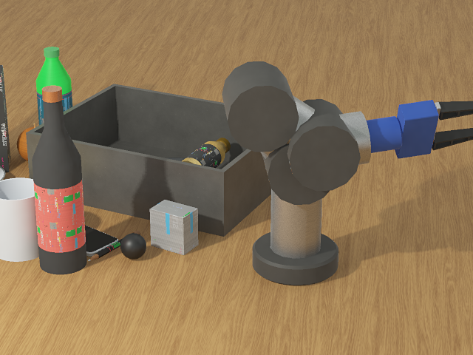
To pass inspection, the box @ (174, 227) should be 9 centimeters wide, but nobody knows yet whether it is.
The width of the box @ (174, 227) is 8 centimeters.
